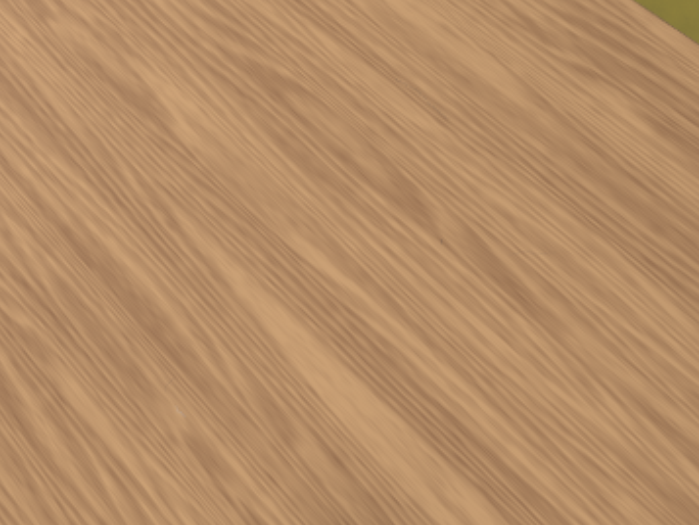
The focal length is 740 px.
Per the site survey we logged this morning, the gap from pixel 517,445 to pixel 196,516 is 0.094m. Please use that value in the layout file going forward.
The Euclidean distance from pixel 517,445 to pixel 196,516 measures 0.094m.
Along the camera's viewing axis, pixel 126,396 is 0.233m out.
